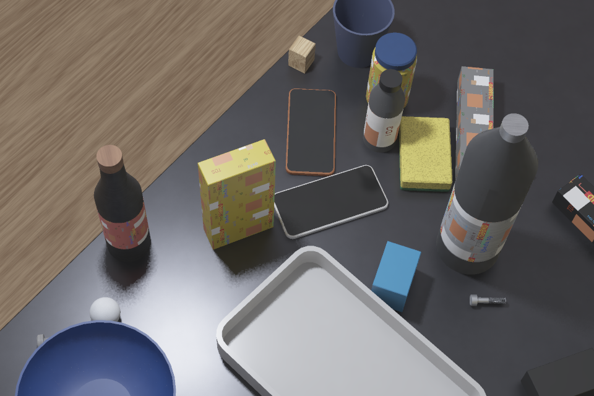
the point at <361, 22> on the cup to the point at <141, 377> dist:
63cm
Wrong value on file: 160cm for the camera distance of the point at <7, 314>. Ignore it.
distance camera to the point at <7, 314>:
229cm
